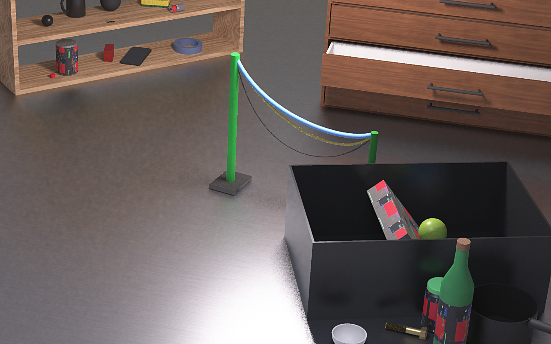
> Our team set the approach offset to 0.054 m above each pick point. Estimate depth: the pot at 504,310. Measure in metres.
2.97
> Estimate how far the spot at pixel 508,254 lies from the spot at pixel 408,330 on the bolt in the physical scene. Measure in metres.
0.3
